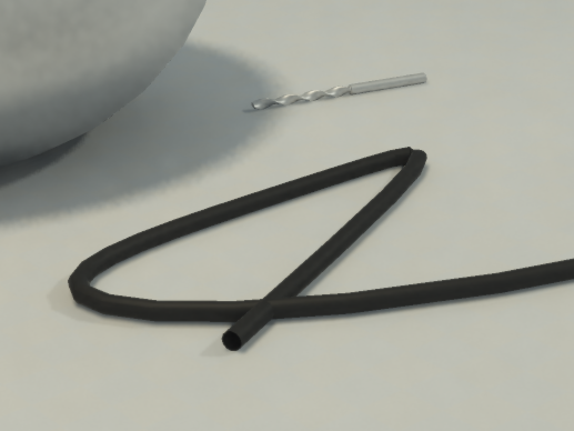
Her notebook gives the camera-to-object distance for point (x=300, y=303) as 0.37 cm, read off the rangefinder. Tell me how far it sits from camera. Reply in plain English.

About 0.371 m, going by the photo. Is 0.37 cm a typo?

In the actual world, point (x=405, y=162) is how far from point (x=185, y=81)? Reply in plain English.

Straight line: 0.119 m.

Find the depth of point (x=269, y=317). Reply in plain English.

It's 0.369 m away.

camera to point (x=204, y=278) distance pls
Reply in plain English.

About 0.398 m from the camera.

